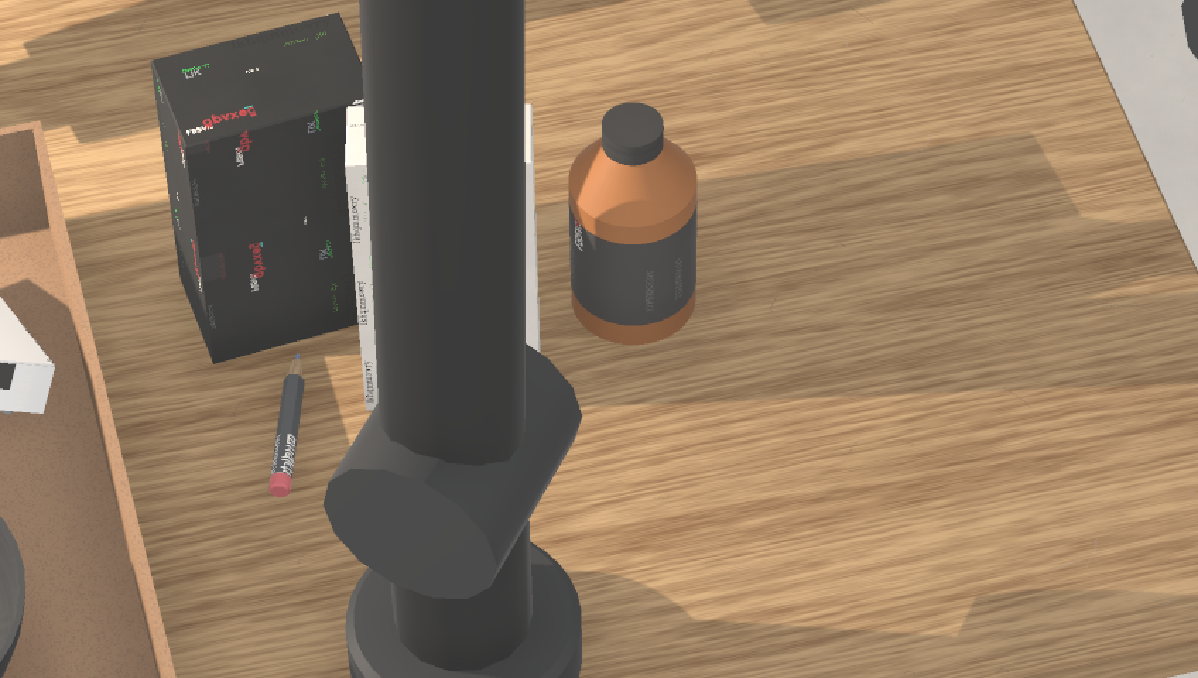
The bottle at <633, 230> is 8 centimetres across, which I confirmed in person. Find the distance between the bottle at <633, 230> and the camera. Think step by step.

Actual size: about 8.0 cm (as stated)
Edges: (570, 223), (695, 223)
Size in the image = 695 - 570 = 125 px
Focal length: about 4020 px
Distance from the camera = focal length * actual size / size in the image = 4020 * 8.0 / 125 = 257.3 cm
